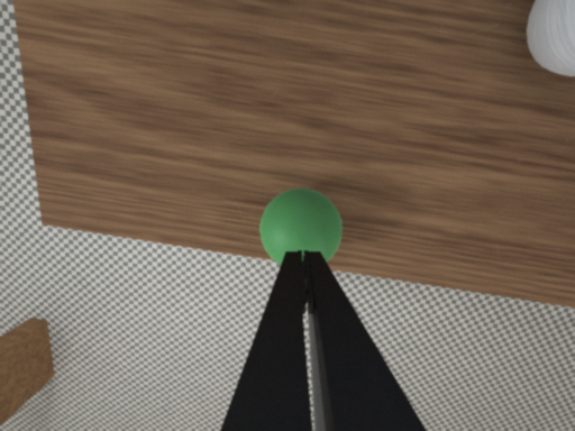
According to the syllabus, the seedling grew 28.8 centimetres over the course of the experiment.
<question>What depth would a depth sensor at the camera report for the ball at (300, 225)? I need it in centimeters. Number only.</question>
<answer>14.2</answer>
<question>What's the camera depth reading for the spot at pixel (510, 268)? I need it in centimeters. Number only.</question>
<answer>20.2</answer>
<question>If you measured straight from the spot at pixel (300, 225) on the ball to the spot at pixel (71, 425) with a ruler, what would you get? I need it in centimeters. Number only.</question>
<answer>229.1</answer>
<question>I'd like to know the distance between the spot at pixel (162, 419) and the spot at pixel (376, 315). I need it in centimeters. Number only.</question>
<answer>140.5</answer>
